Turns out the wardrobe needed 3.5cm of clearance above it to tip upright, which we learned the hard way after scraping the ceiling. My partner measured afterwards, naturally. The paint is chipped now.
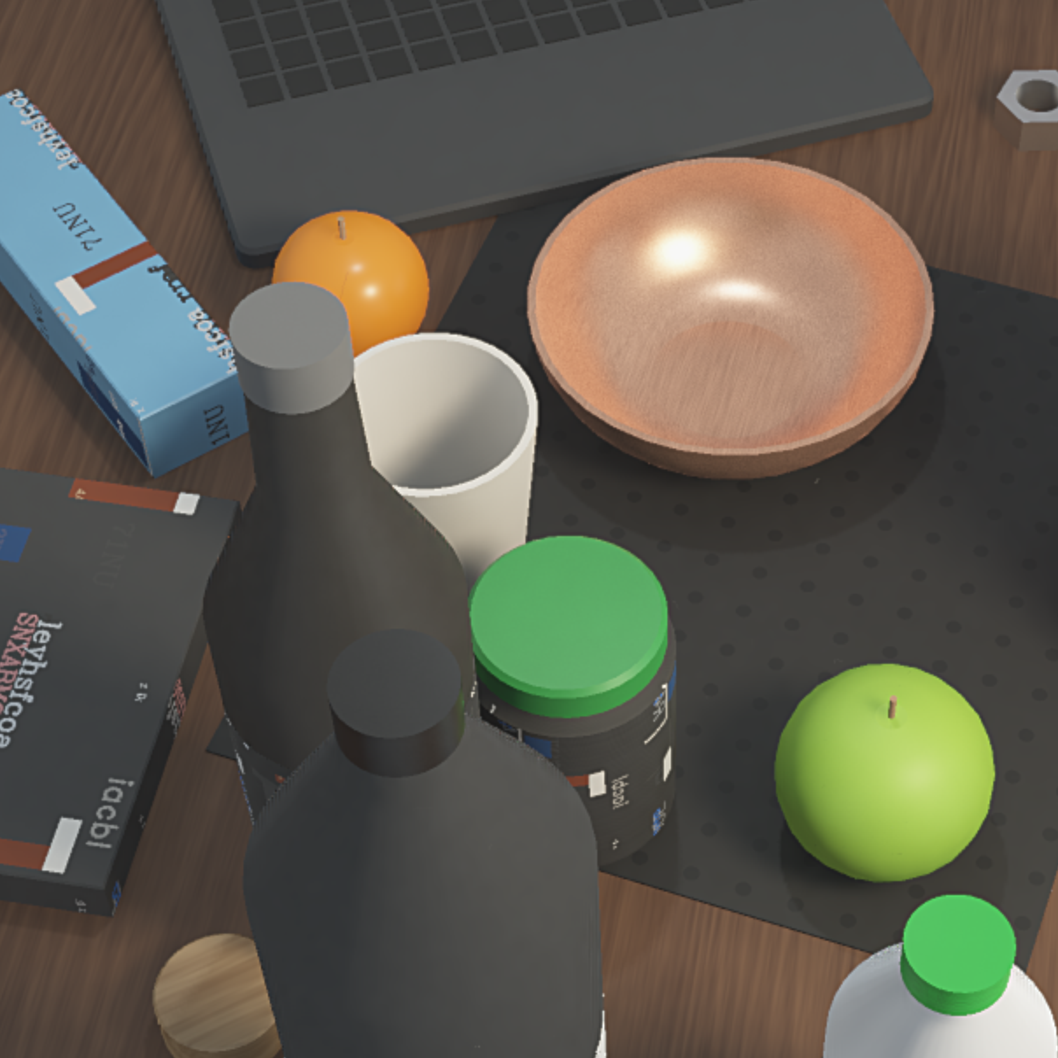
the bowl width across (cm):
15.6
